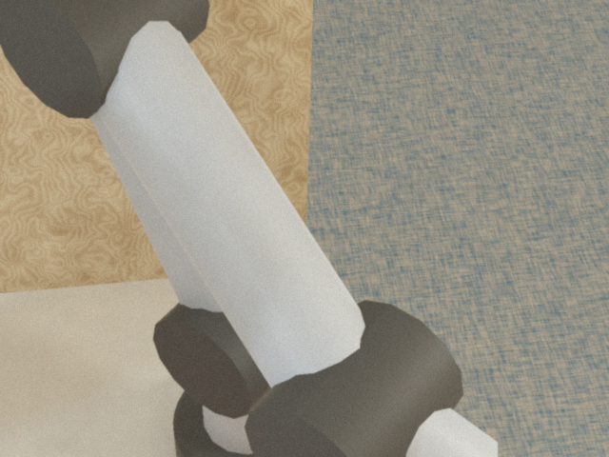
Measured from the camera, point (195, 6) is 62.3 cm away.
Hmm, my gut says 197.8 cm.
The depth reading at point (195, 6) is 62.3 cm.
